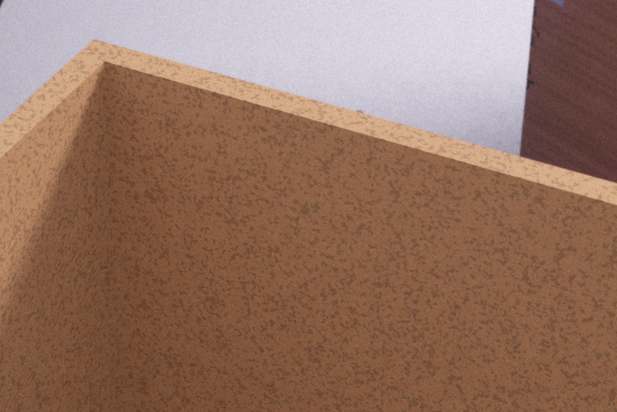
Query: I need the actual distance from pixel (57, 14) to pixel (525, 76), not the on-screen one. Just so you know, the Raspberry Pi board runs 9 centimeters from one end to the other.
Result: 17.2 centimeters
